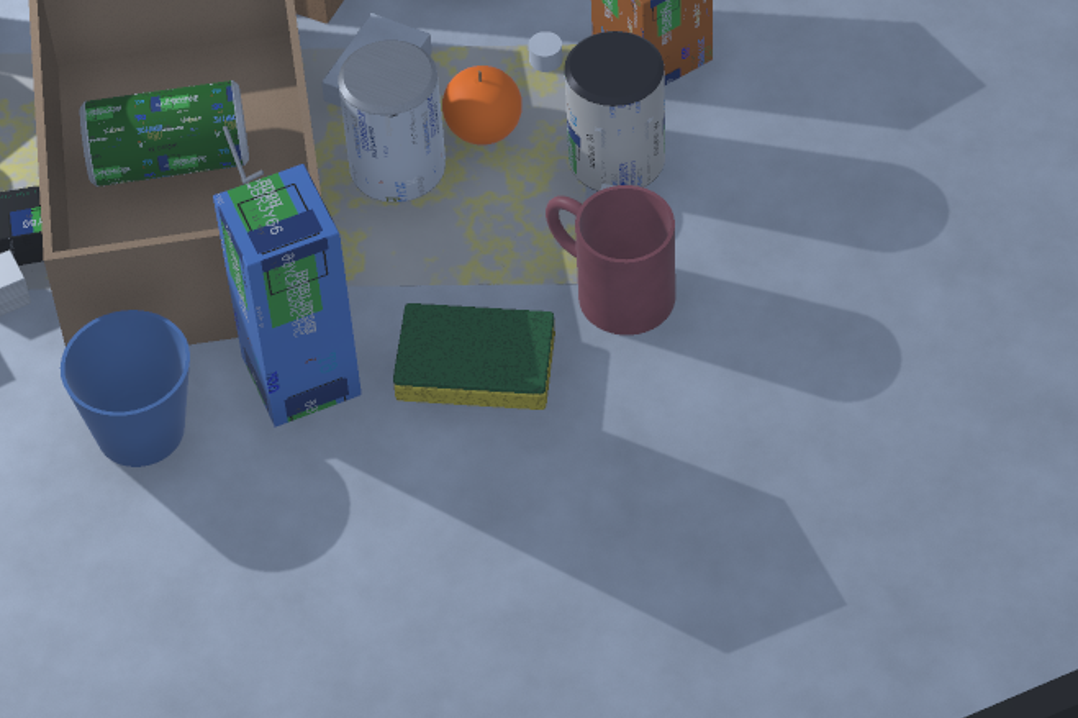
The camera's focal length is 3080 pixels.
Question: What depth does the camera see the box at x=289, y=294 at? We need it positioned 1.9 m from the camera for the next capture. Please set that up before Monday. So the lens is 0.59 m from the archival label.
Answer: 2.11 m

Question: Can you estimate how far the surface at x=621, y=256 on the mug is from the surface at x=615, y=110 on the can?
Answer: 0.11 m

